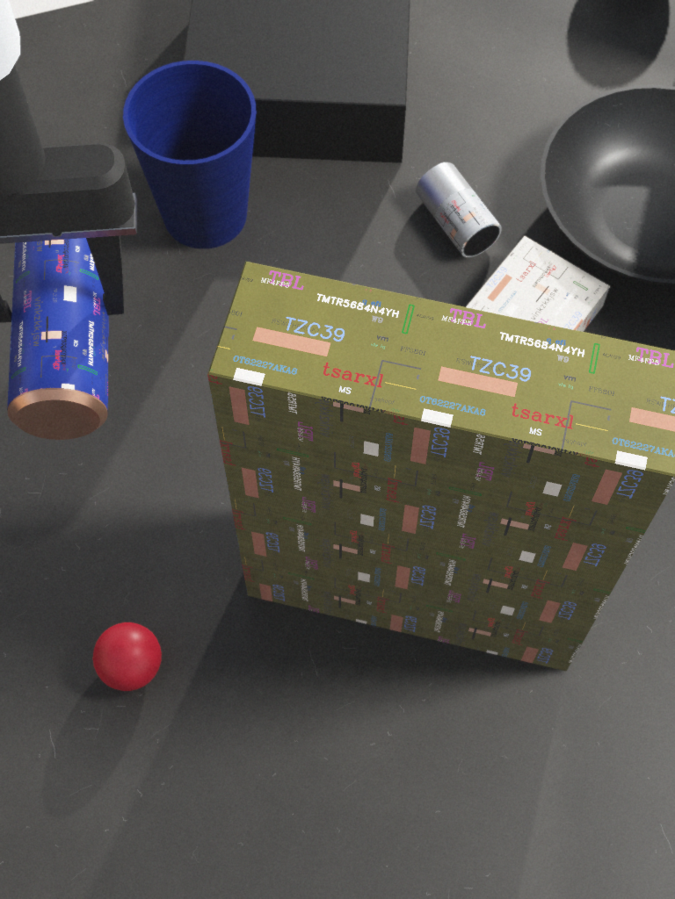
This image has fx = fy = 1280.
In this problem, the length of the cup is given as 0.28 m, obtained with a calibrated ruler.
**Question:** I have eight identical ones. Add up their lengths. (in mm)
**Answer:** 2240

